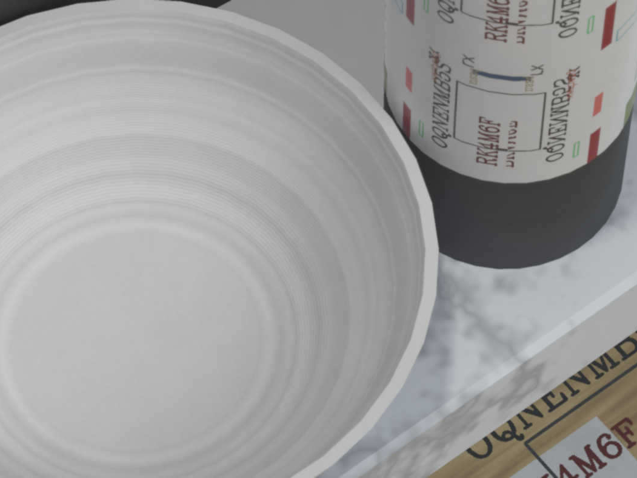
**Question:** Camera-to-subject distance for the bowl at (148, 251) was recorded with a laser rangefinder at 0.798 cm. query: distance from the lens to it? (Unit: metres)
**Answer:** It looks closer to 0.798 meters, so I'd double-check that 0.798 cm.

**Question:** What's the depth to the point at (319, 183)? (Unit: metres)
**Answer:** Approx. 0.788 meters

